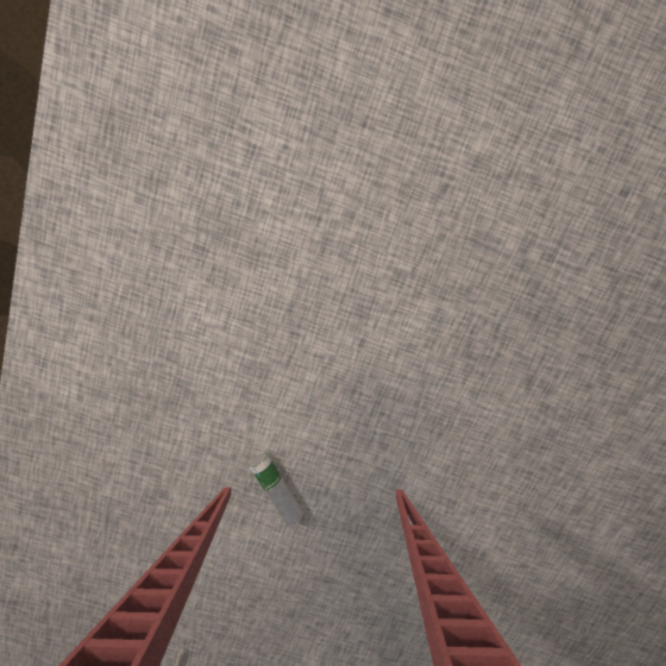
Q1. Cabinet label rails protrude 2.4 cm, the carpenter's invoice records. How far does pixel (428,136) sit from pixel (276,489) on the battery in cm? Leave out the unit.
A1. 30.2

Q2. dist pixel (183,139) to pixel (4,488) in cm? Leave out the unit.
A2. 35.1

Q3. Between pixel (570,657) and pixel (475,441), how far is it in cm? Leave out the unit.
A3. 27.6

